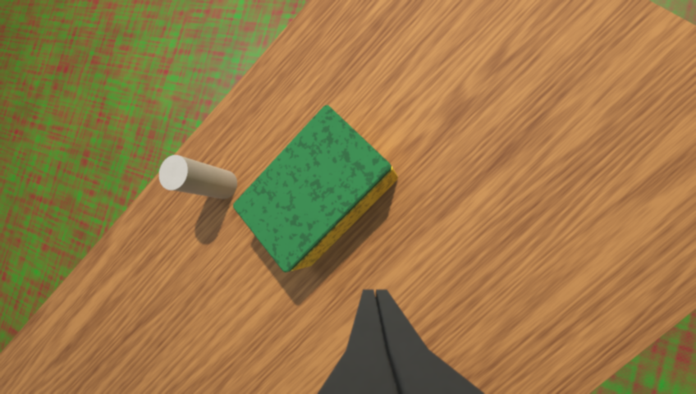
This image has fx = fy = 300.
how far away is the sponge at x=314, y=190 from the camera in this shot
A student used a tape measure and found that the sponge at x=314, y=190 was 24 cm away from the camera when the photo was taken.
24 cm

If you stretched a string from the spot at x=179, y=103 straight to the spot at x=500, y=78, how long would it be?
35.2 cm

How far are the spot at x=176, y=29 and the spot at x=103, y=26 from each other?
13.6 cm

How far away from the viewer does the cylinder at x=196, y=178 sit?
26.7 cm

